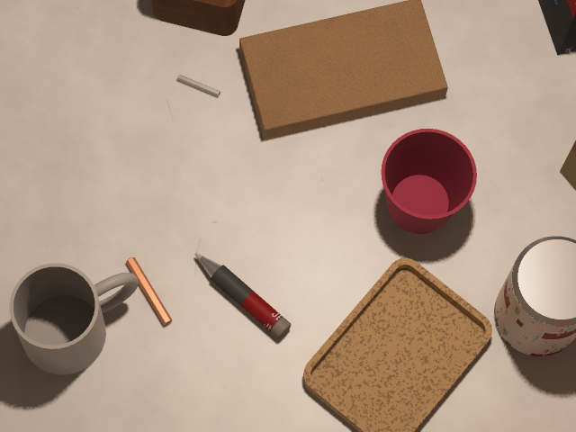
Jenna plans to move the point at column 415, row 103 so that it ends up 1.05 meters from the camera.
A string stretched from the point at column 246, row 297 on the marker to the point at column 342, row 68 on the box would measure 0.22 meters.
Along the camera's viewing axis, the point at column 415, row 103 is 1.59 meters out.
